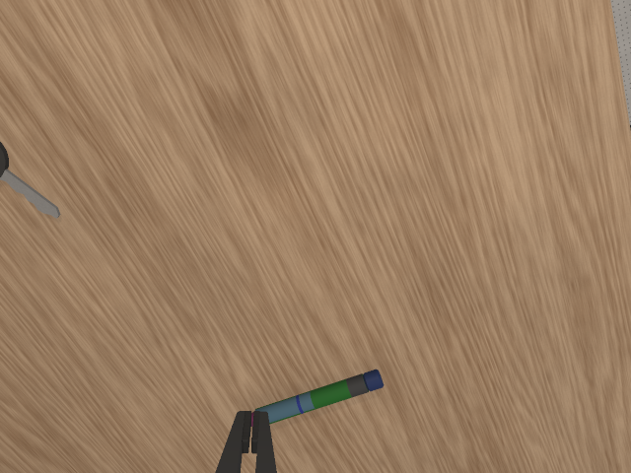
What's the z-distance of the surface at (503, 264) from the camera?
0.23 meters
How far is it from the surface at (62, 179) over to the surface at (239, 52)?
0.099 meters
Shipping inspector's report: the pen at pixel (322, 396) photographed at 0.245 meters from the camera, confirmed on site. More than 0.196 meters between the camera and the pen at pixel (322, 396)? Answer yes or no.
yes
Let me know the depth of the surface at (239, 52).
0.181 meters
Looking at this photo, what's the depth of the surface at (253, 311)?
0.231 meters
